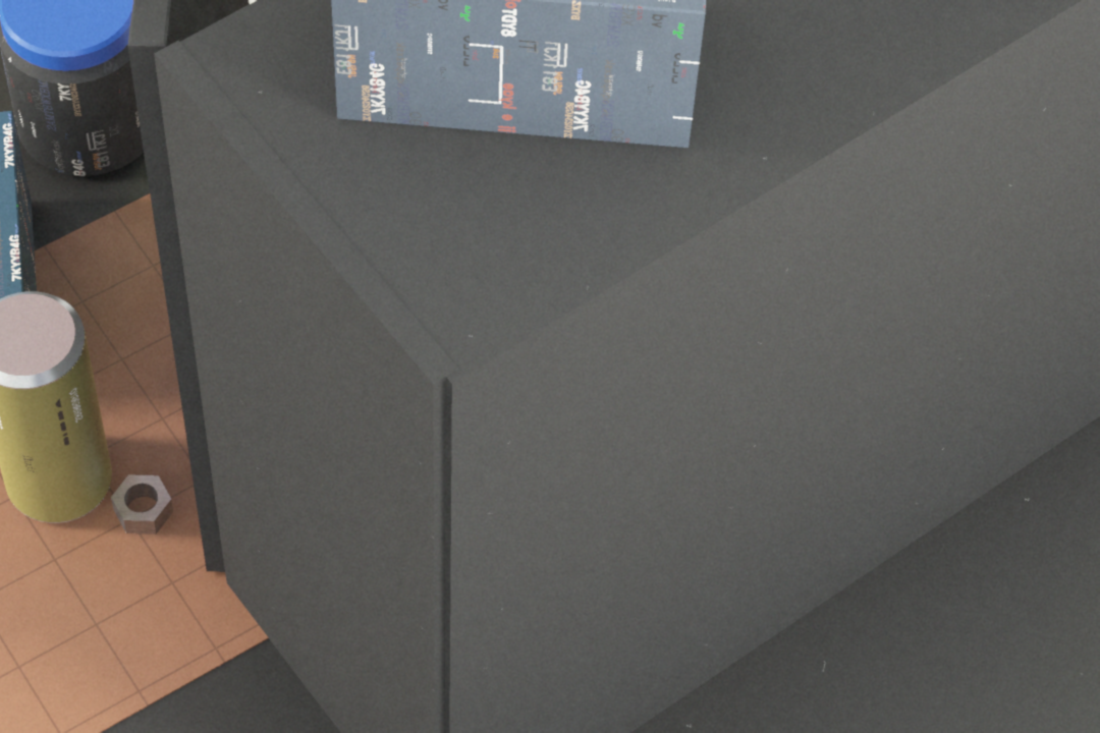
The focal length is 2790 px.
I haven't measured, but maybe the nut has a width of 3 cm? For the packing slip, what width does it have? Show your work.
Distance from the camera ≈ 137.0 cm
Edges: (113, 504), (171, 504)
Apparent span = 171 - 113 = 58 px
Real span = distance from the camera · apparent span / focal length = 137.0 · 58 / 2790 = 2.8 cm
